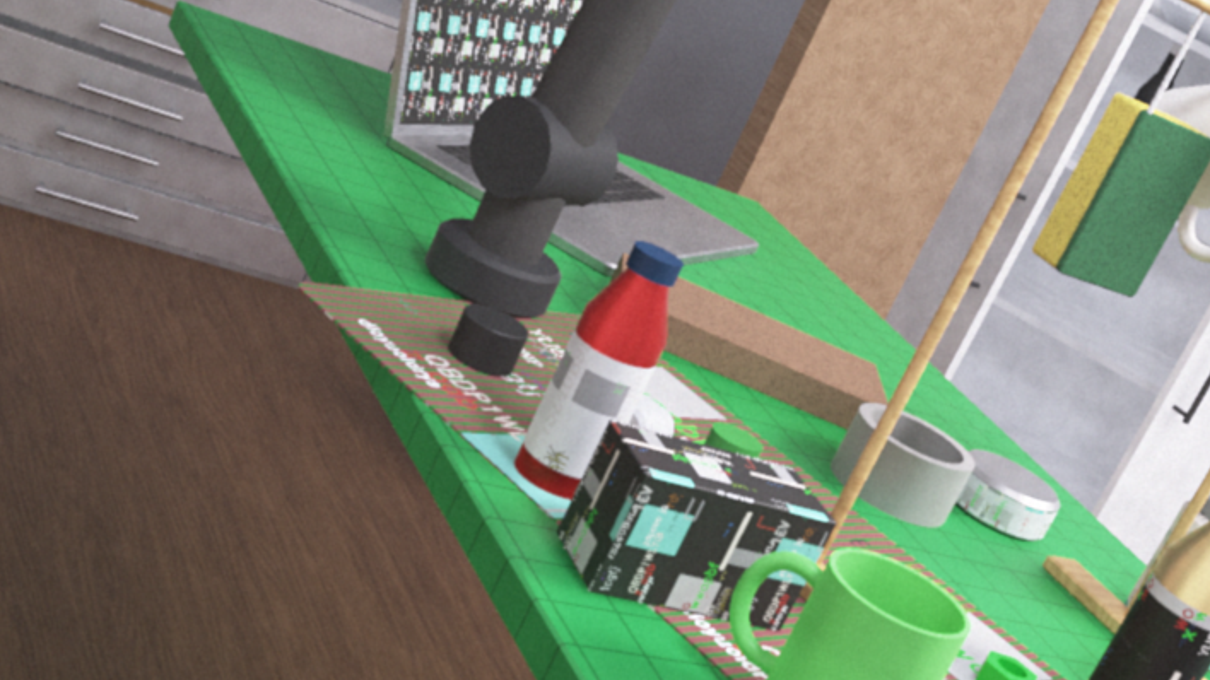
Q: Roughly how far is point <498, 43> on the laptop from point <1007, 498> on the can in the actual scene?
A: 66.7 cm
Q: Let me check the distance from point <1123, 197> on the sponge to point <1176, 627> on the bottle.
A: 25.8 cm
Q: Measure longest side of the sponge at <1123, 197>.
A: 10.7 cm
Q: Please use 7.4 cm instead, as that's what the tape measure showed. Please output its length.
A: 7.4 cm
